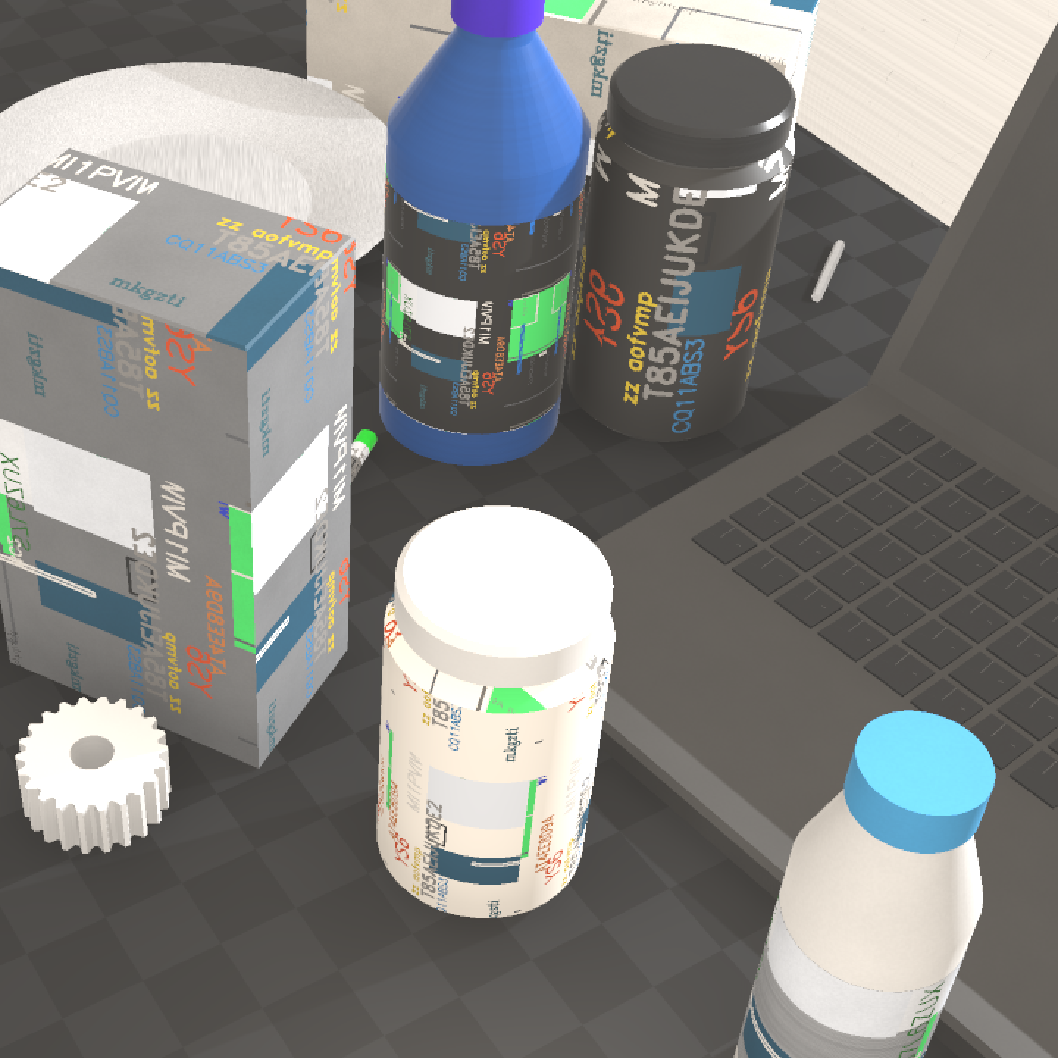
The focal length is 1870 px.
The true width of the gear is 44 mm.
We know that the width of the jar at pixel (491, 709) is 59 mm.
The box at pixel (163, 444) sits 505 mm from the camera.
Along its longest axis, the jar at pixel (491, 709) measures 120 mm.
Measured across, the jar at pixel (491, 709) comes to 59 mm.
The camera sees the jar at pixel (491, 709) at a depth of 472 mm.
